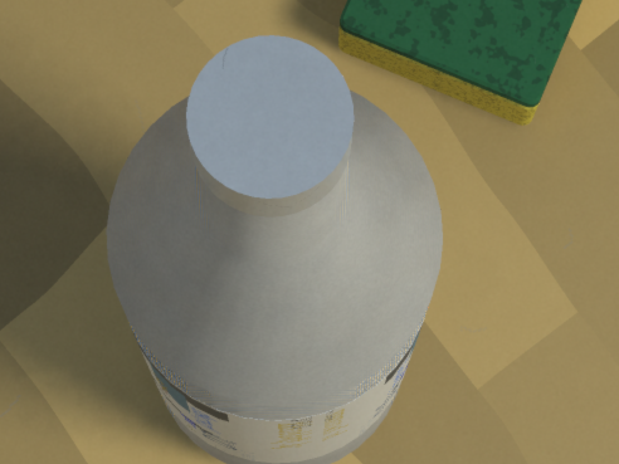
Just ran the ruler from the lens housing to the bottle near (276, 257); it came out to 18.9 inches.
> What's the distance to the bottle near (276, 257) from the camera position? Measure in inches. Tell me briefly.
18.9 inches, going by the figure you gave.
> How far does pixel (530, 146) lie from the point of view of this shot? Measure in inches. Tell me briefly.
29 inches.
